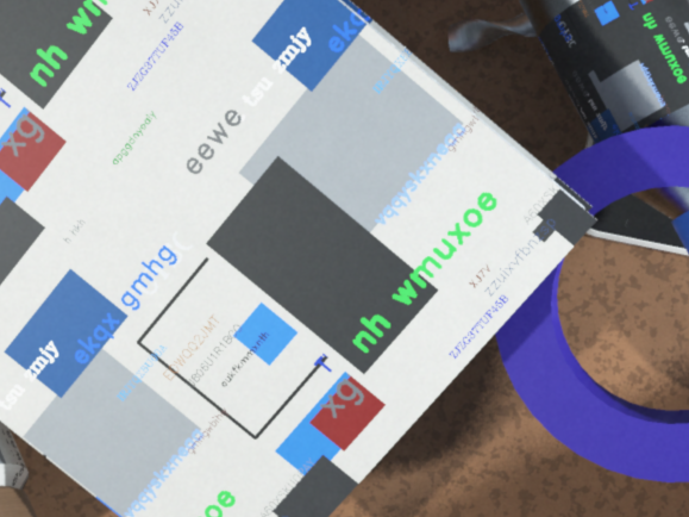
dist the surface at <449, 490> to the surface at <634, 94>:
16.8 cm
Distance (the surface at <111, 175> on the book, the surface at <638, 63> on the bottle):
17.9 cm
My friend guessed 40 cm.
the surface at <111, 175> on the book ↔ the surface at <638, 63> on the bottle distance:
17.9 cm
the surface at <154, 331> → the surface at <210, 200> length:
4.5 cm
